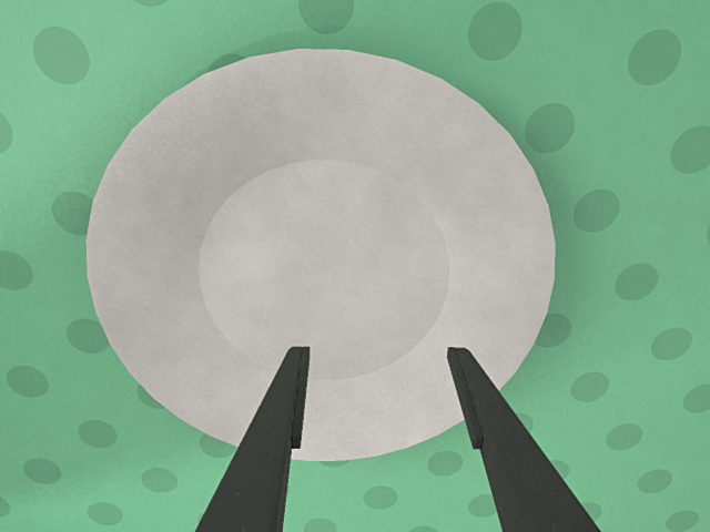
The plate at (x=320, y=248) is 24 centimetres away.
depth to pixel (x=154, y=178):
21 centimetres
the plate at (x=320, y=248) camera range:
24 centimetres
